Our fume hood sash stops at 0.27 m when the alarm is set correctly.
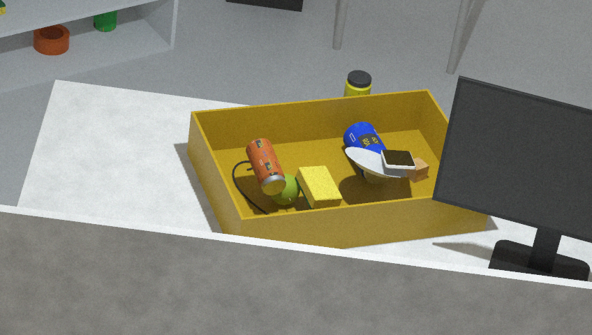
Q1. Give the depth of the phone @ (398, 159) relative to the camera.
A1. ~3.86 m.

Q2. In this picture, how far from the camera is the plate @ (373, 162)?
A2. ~3.9 m.

